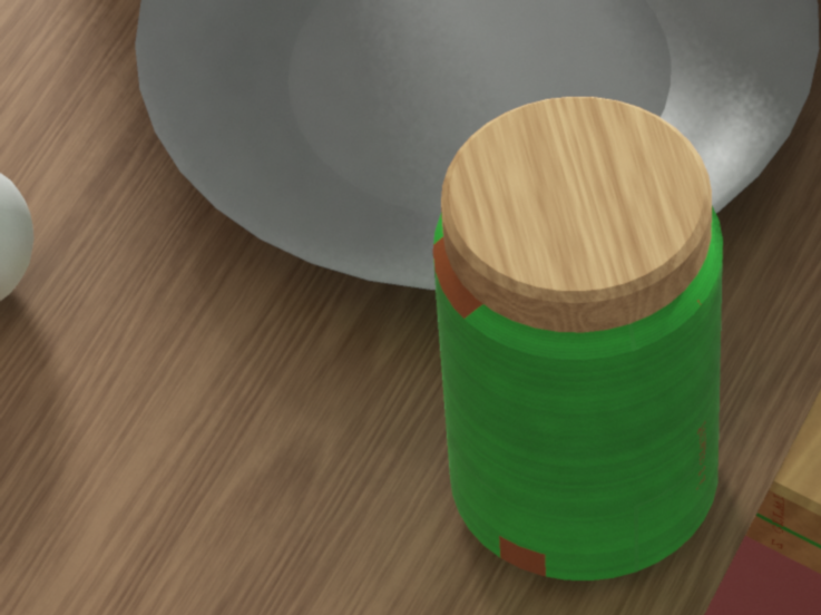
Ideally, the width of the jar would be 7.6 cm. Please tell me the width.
It measures about 6.9 cm.
